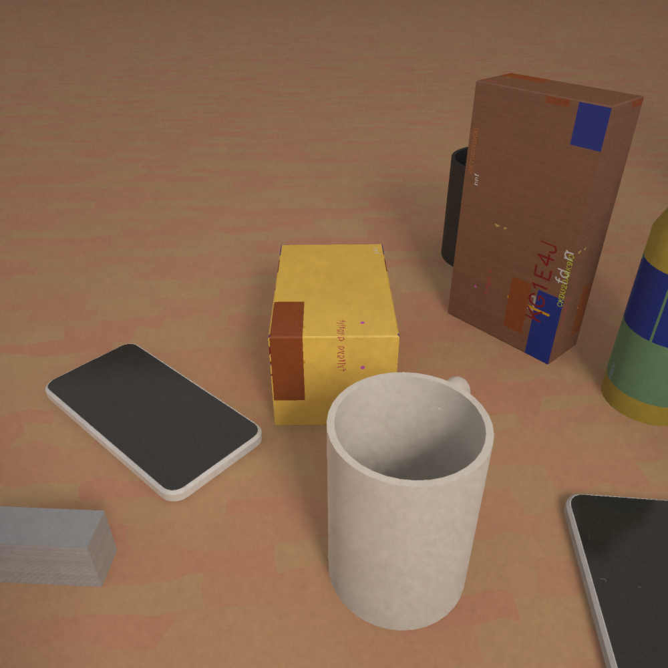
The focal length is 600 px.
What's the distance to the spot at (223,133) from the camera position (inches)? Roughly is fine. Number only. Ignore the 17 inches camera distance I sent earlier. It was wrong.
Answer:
35
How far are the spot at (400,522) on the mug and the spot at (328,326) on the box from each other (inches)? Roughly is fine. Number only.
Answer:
6
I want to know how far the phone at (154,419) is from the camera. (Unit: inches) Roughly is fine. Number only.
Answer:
14
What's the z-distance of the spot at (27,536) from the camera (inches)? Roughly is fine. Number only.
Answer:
11
